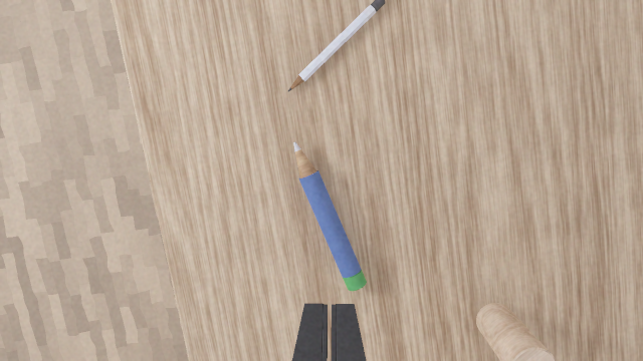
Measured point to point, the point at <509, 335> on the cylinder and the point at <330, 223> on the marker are 16.1 centimetres apart.
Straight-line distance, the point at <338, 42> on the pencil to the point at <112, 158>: 83.7 centimetres.
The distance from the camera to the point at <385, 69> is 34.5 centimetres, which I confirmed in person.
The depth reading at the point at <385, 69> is 34.5 centimetres.
